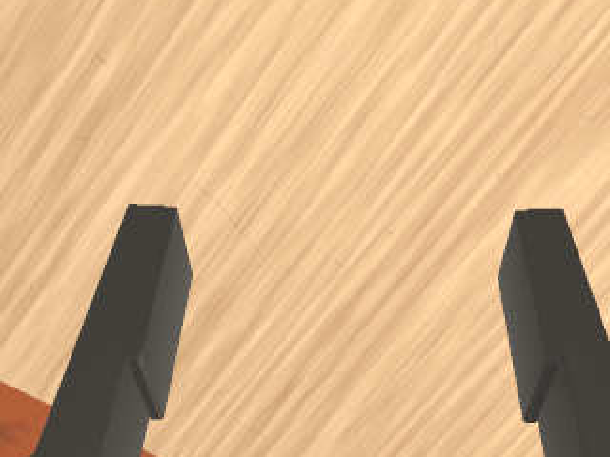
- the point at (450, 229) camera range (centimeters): 19.9
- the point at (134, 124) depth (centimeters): 18.2
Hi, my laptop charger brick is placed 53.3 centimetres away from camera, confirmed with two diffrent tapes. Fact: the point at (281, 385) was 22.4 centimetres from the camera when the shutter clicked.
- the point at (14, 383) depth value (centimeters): 21.8
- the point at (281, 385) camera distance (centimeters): 22.4
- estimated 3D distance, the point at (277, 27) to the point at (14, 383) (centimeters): 12.9
